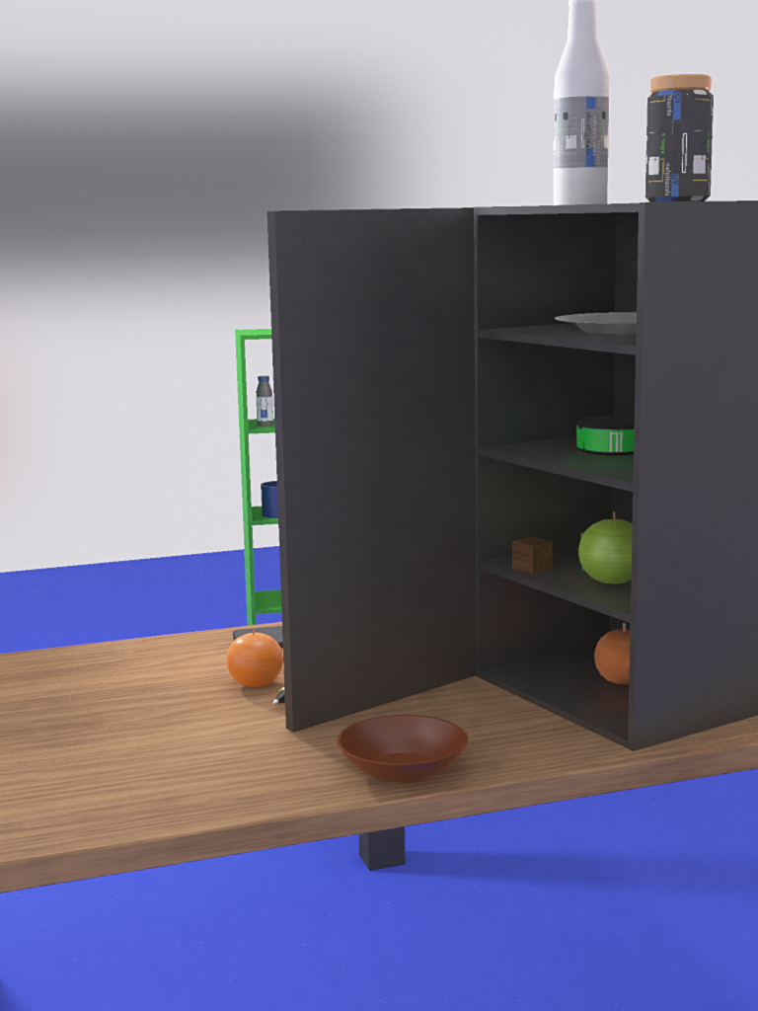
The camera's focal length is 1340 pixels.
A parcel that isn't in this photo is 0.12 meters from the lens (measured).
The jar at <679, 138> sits 1.37 meters from the camera.
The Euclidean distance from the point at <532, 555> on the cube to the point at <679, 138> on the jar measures 0.49 meters.
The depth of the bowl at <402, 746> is 1.44 meters.
